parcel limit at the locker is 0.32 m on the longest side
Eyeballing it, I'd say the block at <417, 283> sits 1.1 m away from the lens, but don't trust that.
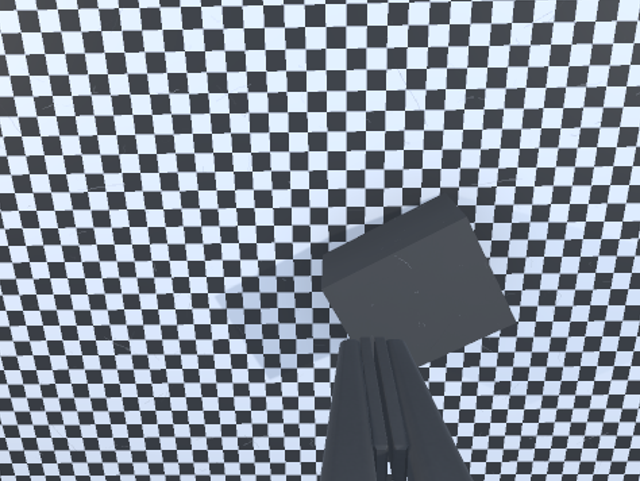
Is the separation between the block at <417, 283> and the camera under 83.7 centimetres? yes
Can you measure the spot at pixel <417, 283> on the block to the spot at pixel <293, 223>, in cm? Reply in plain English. A string stretched from the spot at pixel <417, 283> on the block to the spot at pixel <293, 223> would measure 7.3 centimetres.
